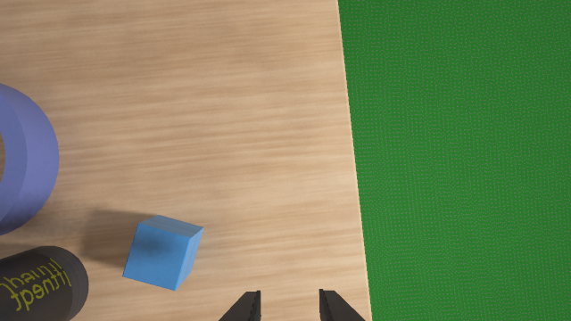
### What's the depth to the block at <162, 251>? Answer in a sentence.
The block at <162, 251> has a depth from the camera of 15.8 cm.

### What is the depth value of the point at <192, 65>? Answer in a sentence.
Measured from the camera, the point at <192, 65> is 19 cm away.

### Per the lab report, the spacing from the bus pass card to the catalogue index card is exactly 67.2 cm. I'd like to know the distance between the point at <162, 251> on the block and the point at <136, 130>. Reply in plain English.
Straight-line distance, the point at <162, 251> on the block to the point at <136, 130>: 8 cm.

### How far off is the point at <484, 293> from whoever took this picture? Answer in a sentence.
Seen from the camera, the point at <484, 293> lies at a depth of 96.7 cm.

